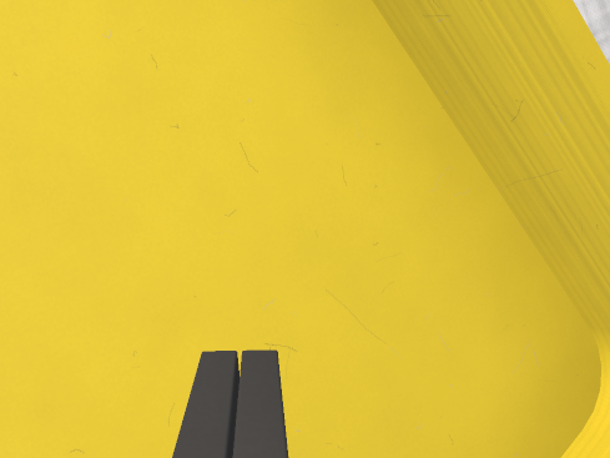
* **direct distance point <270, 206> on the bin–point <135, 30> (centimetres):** 5.4
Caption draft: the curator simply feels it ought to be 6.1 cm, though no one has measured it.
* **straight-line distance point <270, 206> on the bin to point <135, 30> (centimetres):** 5.4
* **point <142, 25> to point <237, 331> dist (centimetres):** 7.9
